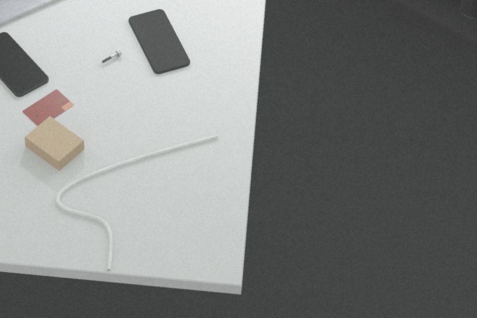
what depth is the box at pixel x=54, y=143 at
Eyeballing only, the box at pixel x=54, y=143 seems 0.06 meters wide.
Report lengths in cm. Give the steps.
Actual size ≈ 9.4 cm
Opposite edges: (34, 129), (74, 157)
Apparent size = √((74 - 34)² + (157 - 129)²) = 49 px
Focal length ≈ 1530 px
Distance = focal length × actual size / apparent size = 1530 × 9.4 / 49 = 293.5 cm
